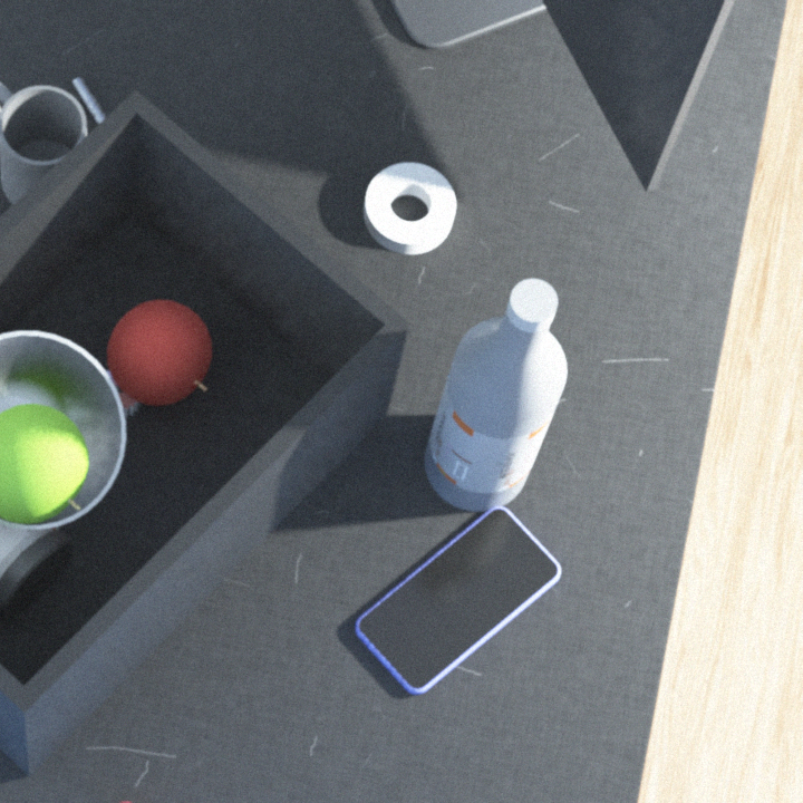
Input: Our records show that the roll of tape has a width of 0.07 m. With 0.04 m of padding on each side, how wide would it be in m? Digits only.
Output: 0.15
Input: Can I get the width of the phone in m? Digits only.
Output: 0.07
